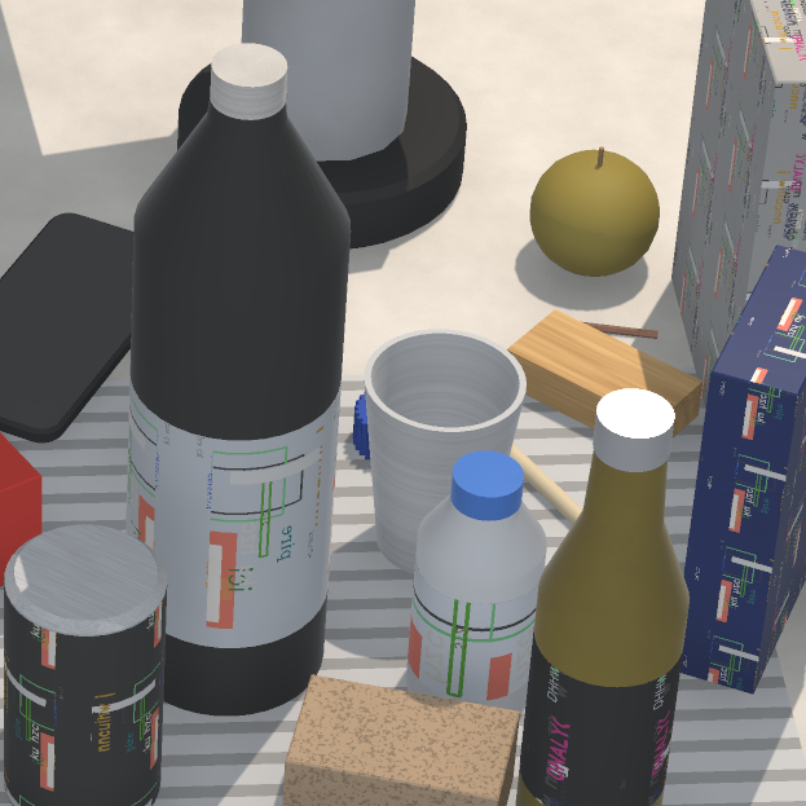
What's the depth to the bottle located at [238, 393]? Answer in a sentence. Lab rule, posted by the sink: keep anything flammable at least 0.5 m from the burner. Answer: Its depth is about 1.73 m.
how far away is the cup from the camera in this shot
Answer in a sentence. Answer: It's 1.93 m away.
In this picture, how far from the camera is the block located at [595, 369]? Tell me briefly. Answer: Looks like 2 m.
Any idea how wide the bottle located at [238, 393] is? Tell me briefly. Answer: 0.09 m wide.
